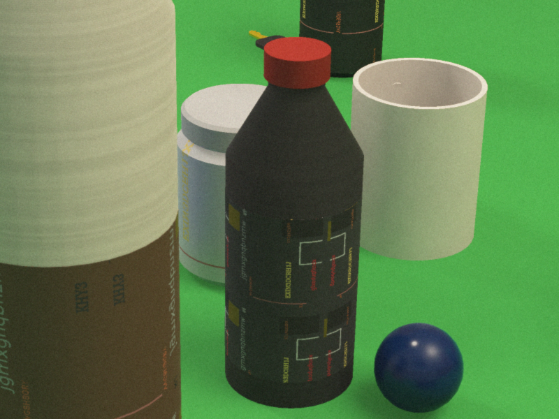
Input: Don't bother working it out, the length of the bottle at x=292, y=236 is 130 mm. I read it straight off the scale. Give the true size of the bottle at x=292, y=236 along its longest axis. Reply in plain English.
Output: 130 mm end to end.
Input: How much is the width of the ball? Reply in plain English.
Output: 31 mm wide.
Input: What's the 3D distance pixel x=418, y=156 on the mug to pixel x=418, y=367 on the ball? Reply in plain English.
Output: I get 120 mm.
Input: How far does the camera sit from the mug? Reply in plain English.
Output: Depth: 577 mm.
